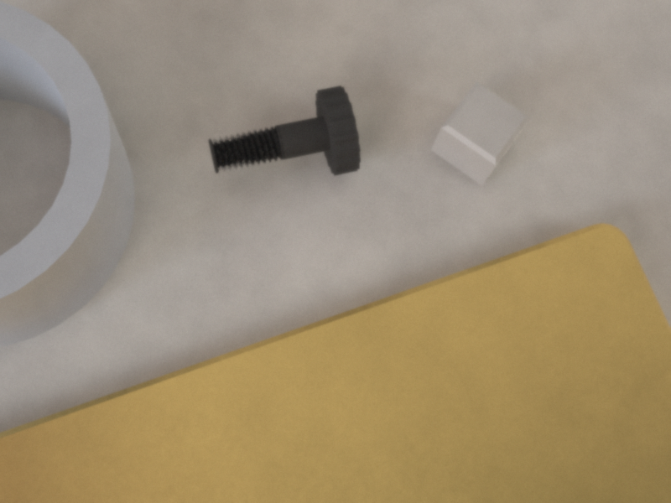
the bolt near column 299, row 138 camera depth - 11.1 inches
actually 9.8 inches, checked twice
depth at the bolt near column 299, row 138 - 9.8 inches
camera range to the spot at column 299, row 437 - 9.1 inches
